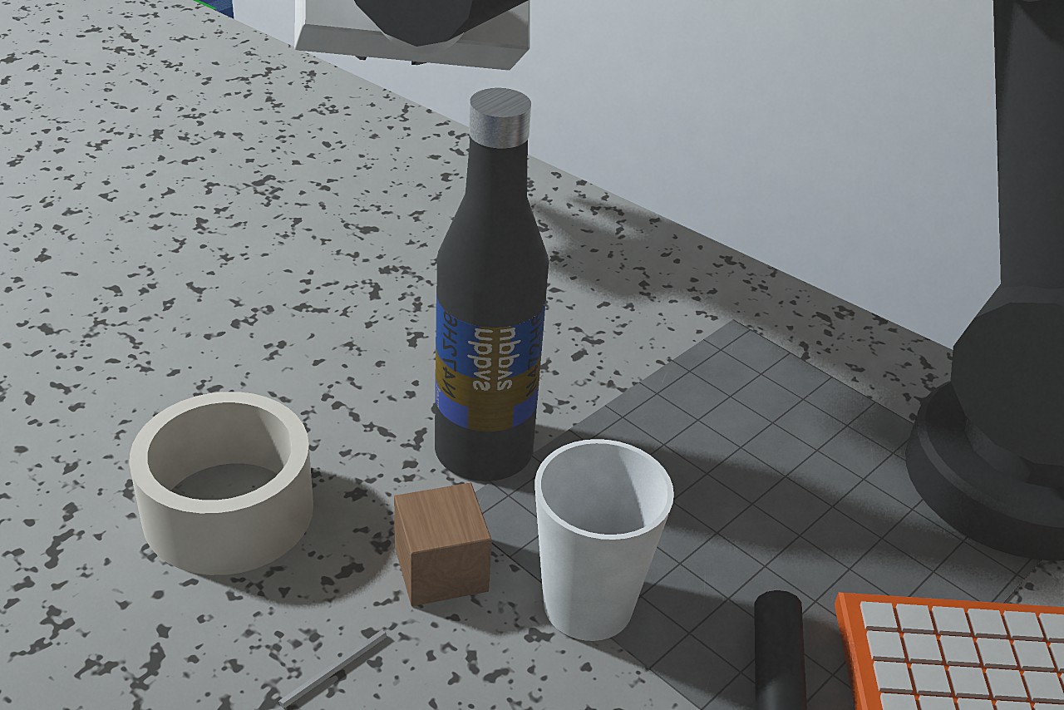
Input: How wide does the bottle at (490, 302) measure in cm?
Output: approx. 5.8 centimeters
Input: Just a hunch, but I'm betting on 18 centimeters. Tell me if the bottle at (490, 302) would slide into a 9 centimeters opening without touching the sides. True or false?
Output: true
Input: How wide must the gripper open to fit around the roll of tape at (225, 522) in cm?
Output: approx. 9 centimeters
